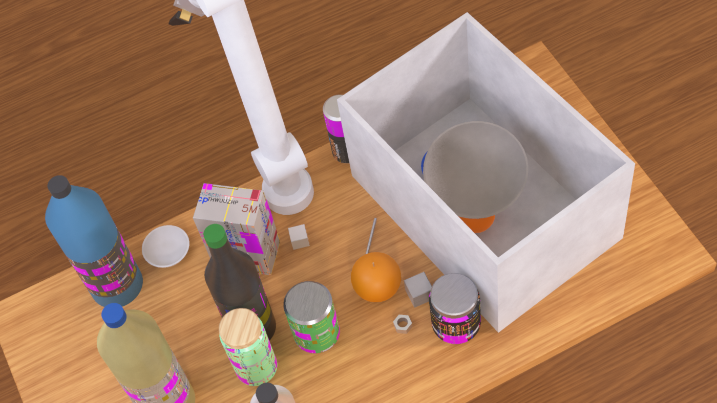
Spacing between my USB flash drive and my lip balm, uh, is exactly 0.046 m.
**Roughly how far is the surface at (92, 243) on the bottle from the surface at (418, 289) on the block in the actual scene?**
Approximately 0.5 m.

